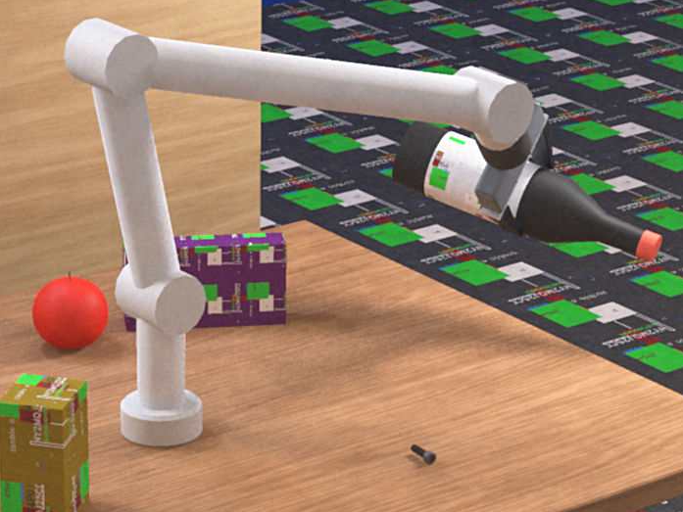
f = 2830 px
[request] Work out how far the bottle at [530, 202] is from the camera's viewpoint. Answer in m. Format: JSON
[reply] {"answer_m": 3.05}
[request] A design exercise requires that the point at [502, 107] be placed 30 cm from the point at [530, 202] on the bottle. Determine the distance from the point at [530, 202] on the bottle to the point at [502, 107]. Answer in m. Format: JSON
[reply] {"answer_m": 0.29}
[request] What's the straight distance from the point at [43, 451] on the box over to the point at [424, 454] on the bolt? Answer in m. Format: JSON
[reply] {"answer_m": 0.4}
